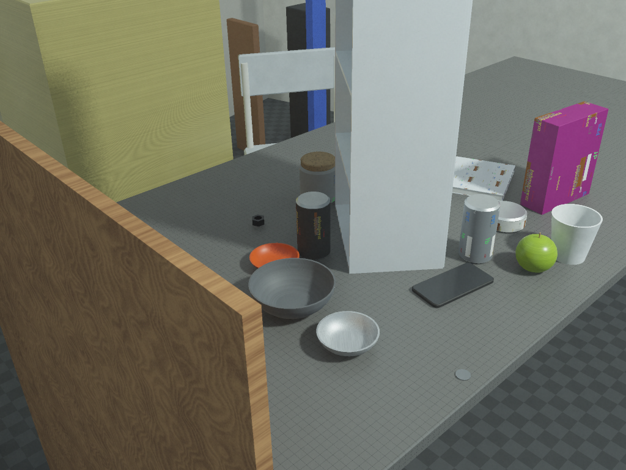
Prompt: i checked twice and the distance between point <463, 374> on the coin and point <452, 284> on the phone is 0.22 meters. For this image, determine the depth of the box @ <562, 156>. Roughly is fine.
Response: ~1.31 meters

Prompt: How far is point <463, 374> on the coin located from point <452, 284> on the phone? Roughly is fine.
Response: 0.22 meters

